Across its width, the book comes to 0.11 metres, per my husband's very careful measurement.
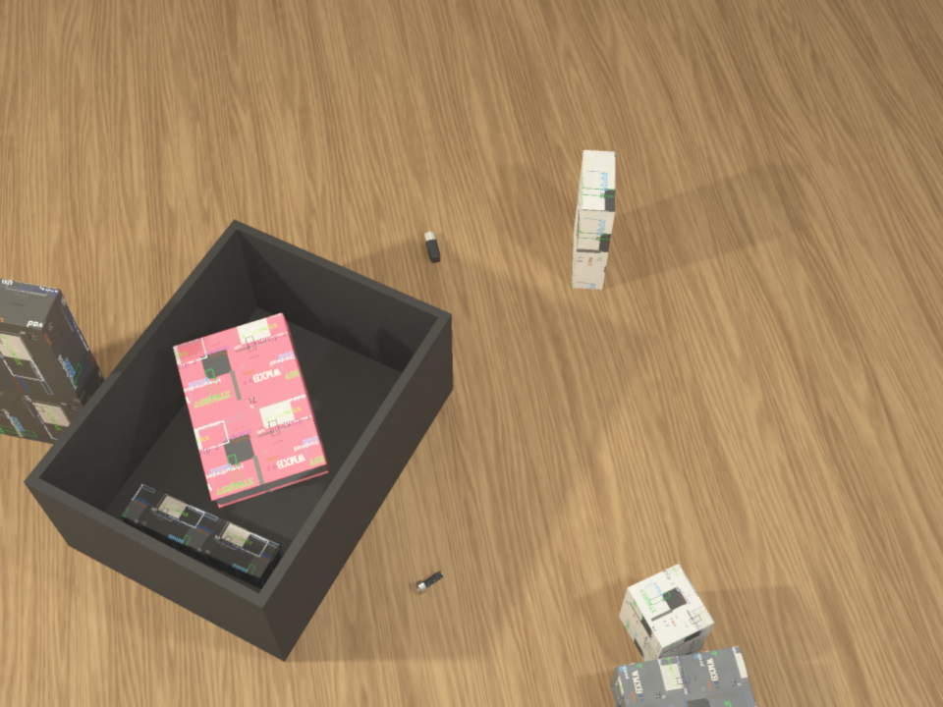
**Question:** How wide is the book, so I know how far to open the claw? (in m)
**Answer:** 0.11 metres

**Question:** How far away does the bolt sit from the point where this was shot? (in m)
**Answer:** 1.15 metres

